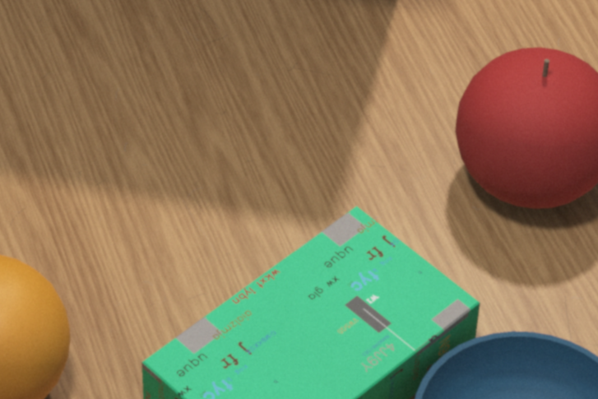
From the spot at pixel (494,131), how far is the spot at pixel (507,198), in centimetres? 4 cm
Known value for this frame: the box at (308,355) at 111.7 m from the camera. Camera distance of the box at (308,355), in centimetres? That 111.7 m doesn't fit this picture. I'd estimate 111.7 cm.
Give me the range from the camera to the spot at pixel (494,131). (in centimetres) 118 cm
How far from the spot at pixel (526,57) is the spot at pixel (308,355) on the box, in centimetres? 19.4 cm
